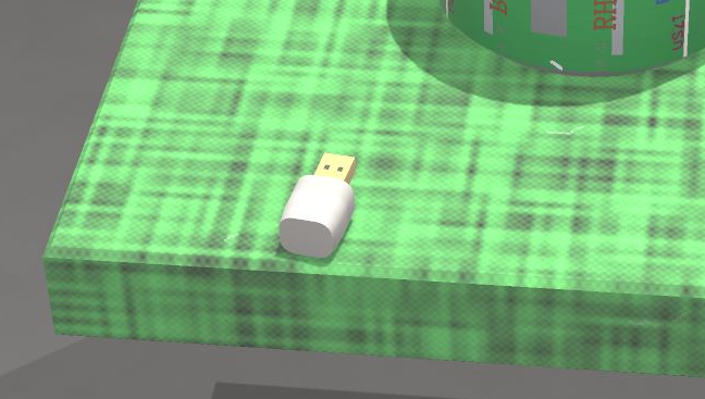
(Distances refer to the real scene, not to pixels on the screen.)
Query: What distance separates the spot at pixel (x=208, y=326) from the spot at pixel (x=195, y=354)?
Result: 912 millimeters
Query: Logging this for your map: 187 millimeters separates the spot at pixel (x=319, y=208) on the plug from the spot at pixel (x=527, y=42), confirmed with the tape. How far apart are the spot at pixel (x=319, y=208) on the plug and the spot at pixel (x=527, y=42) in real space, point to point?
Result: 187 millimeters
